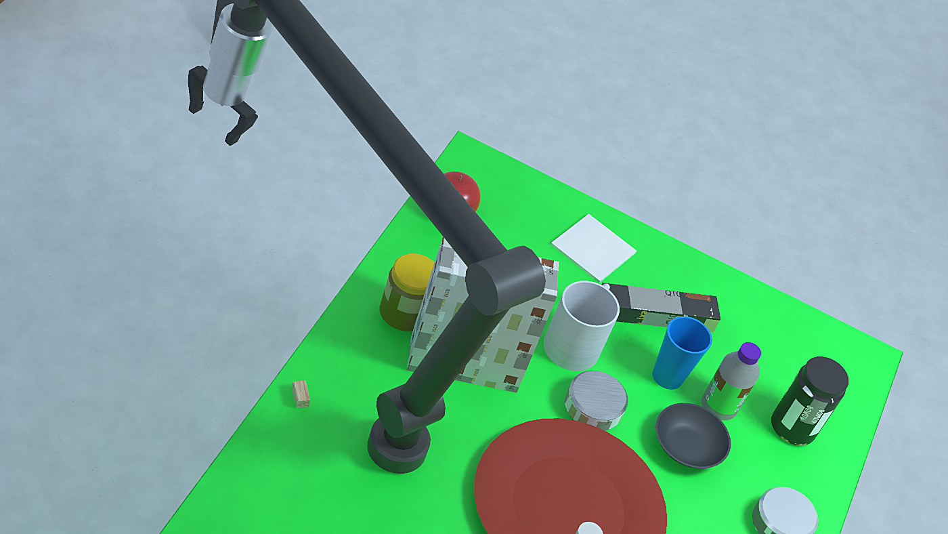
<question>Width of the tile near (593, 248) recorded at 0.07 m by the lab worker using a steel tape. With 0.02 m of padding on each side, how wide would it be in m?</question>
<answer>0.11</answer>
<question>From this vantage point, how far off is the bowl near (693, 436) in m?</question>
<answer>1.64</answer>
